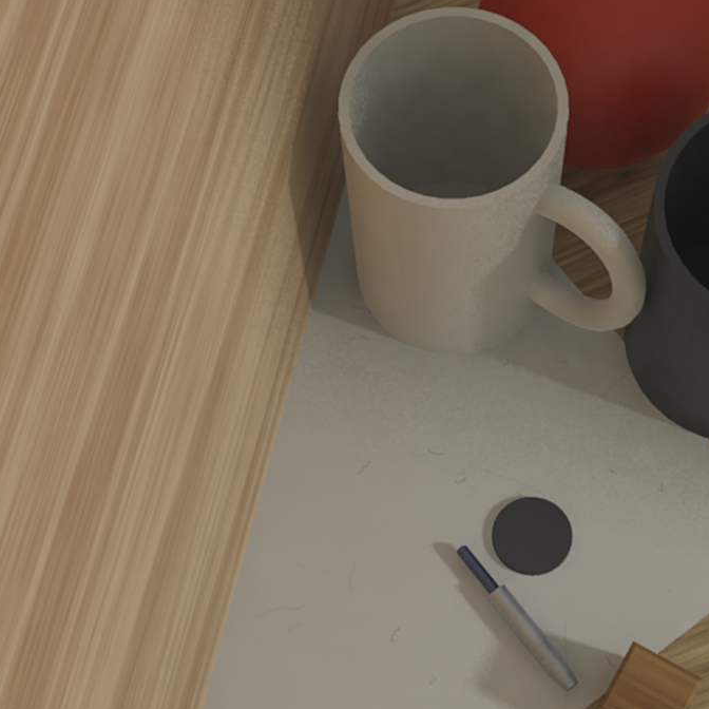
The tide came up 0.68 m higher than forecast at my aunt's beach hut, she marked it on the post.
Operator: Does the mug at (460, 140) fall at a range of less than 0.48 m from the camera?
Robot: No
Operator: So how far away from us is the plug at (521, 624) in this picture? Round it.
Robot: 0.56 m
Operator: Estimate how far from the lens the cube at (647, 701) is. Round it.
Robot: 0.53 m
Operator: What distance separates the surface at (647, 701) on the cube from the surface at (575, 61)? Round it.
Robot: 0.2 m
